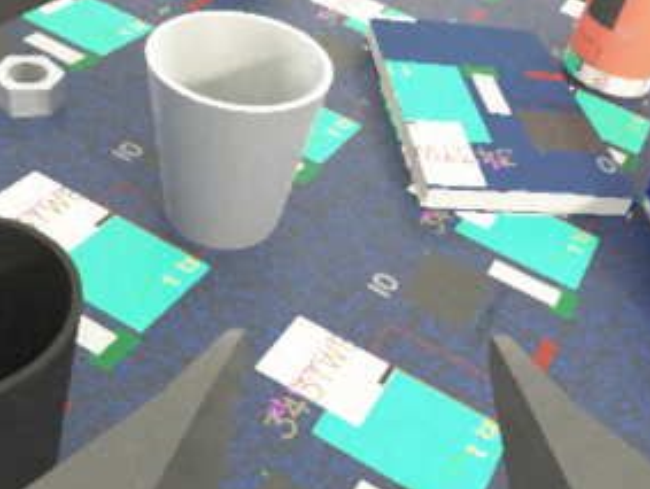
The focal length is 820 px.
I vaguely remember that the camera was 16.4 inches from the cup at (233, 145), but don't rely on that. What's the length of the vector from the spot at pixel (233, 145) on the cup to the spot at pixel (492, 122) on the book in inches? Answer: 8 inches
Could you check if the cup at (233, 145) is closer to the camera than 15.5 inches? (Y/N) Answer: Y
